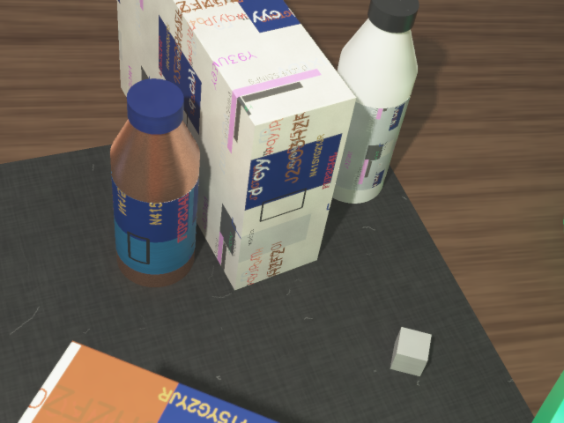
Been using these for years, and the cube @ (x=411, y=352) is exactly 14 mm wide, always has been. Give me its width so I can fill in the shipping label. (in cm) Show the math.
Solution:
Actual size = 1.4 cm (given)
No estimate is needed, so the answer is 1.4 cm.
